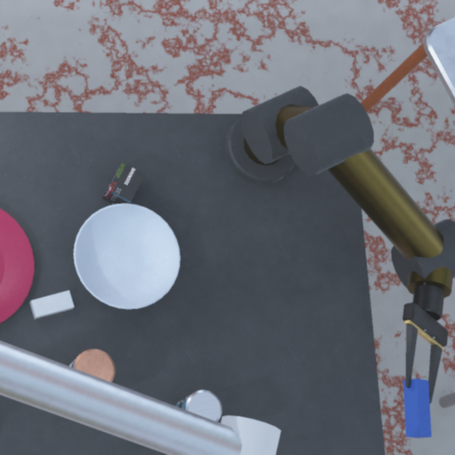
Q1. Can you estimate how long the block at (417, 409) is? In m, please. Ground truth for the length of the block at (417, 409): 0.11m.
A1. 0.11m

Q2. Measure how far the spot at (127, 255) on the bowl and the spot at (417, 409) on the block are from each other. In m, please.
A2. 0.62m

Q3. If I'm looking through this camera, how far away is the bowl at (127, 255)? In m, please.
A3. 2.93m

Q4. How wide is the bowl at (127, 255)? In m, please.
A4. 0.21m

